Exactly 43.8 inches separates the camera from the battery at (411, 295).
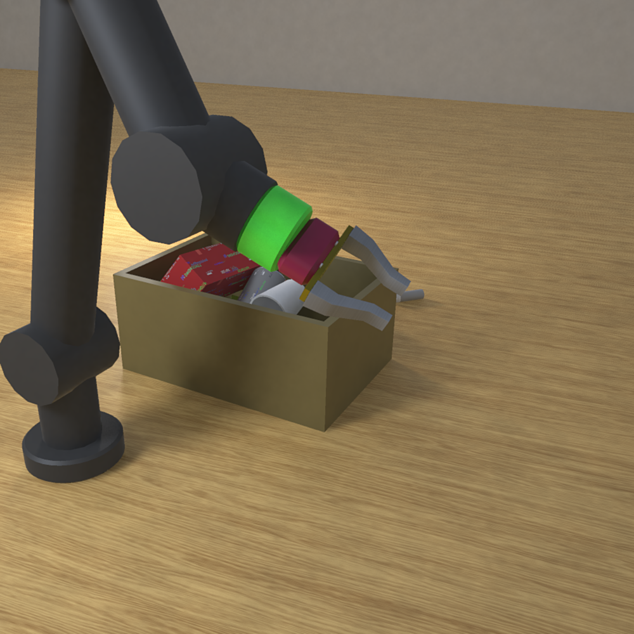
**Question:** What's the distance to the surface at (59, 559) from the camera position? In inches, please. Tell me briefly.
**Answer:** The surface at (59, 559) sits 23.6 inches from the camera.

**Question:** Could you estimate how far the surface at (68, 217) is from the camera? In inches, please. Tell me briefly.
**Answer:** Along the camera's viewing axis, the surface at (68, 217) is 22.8 inches out.

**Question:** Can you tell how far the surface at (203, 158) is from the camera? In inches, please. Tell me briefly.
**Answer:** The camera sees the surface at (203, 158) at a depth of 17.8 inches.

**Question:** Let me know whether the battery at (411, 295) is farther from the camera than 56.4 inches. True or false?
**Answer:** false

